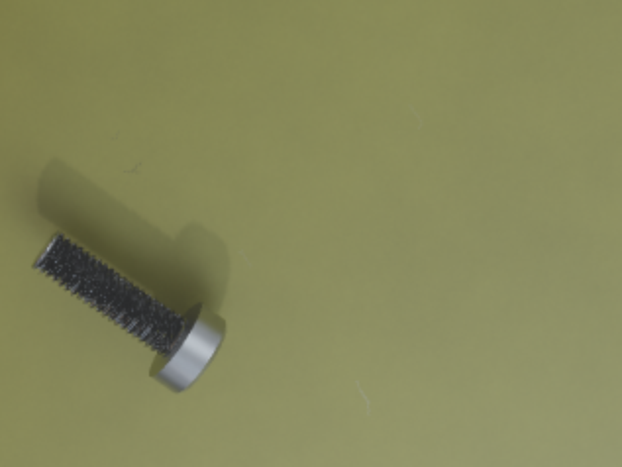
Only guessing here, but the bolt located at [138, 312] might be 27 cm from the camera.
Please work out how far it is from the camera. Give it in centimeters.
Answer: 26.5
